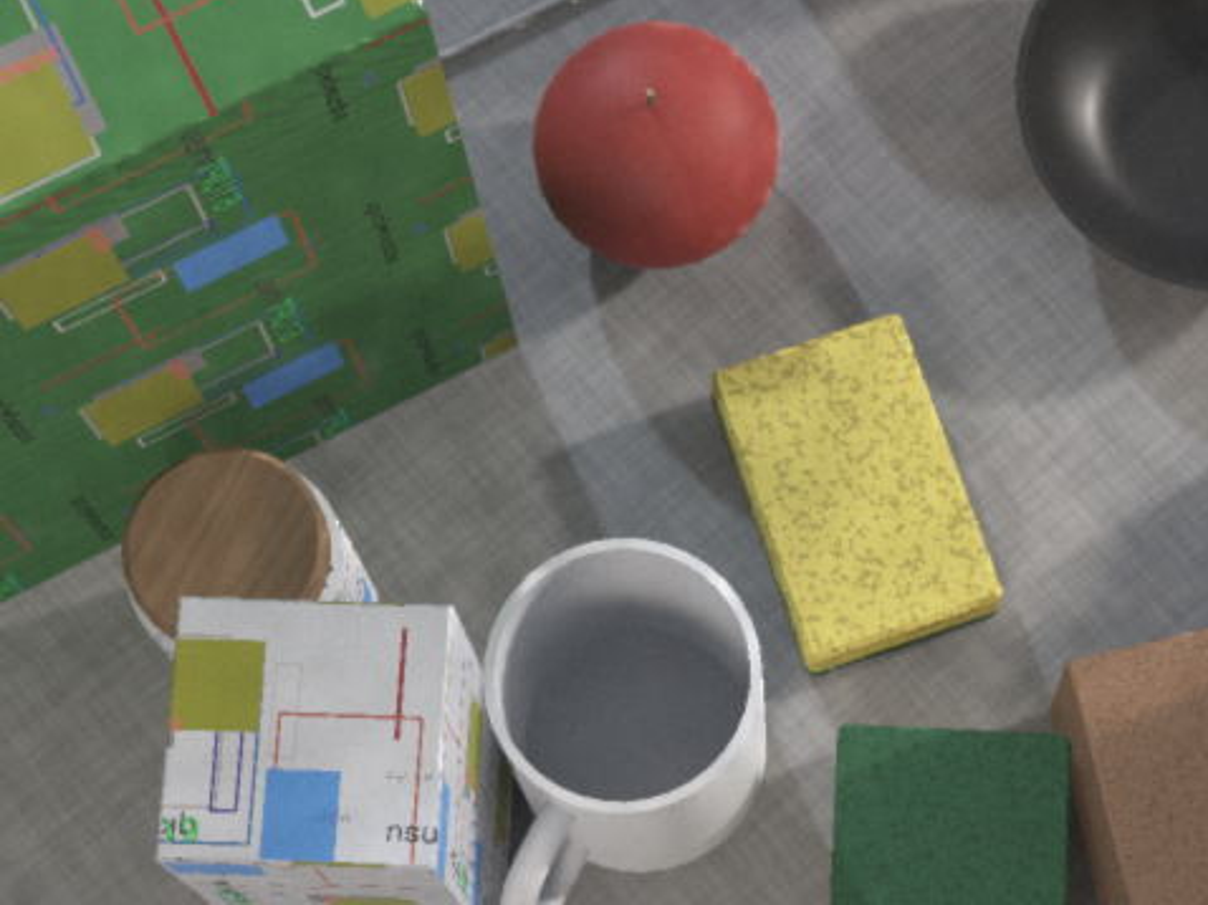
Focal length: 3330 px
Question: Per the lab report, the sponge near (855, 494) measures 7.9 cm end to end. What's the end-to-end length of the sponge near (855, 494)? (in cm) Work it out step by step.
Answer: Real span ~ 7.9 cm (given)
There's nothing to calculate: the length is 7.9 cm.
